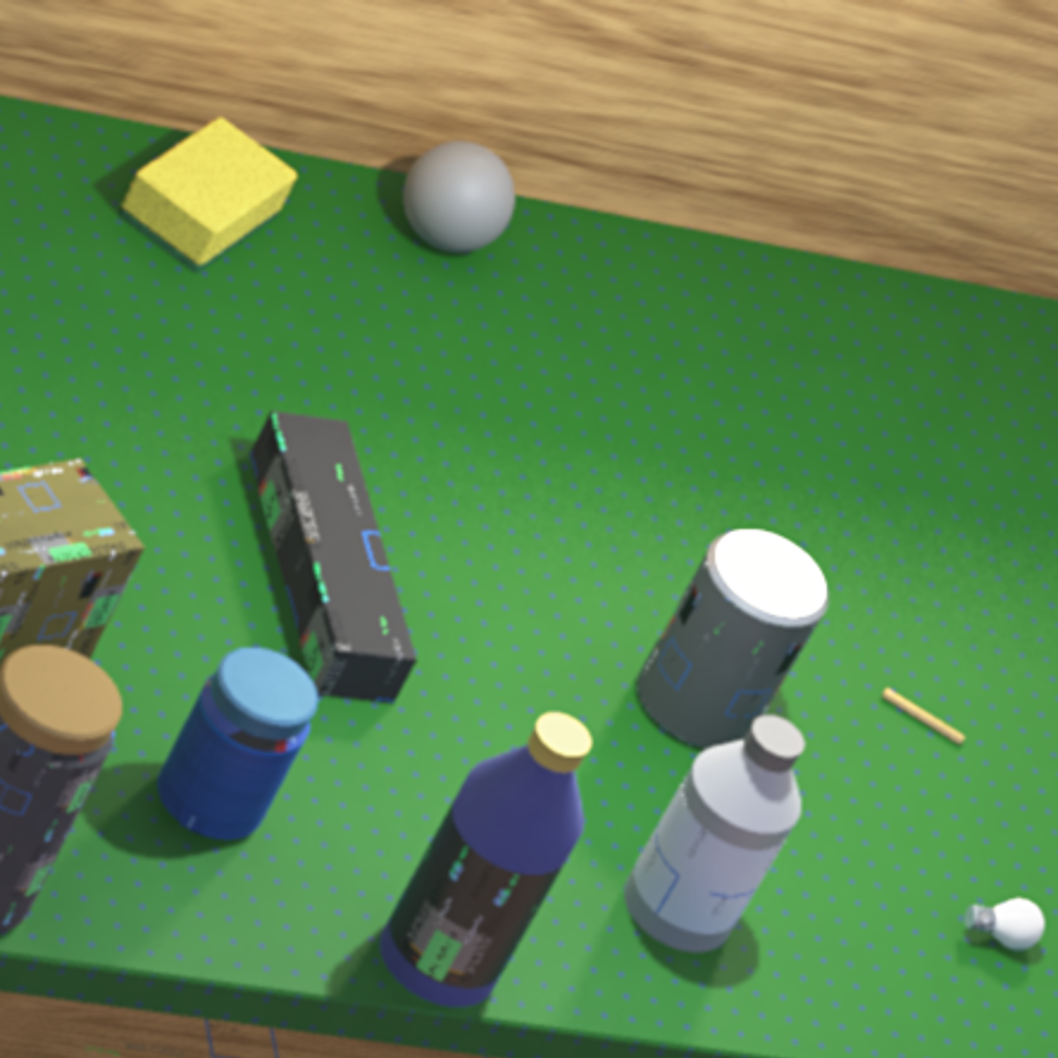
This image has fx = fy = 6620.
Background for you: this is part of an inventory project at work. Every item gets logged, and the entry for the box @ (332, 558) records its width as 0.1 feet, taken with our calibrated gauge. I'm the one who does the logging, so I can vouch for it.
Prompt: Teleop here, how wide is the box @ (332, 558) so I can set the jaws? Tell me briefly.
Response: Using the given value, 0.1 feet.

